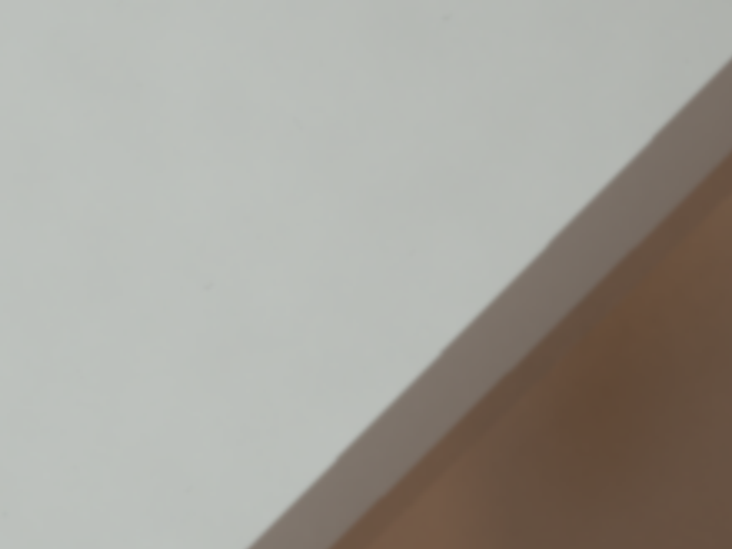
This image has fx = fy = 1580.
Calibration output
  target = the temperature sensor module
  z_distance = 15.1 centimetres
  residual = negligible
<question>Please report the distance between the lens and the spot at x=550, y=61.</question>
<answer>83.1 centimetres</answer>
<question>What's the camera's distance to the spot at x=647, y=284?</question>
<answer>13 centimetres</answer>
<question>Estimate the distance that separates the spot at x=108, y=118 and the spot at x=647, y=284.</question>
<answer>77.5 centimetres</answer>
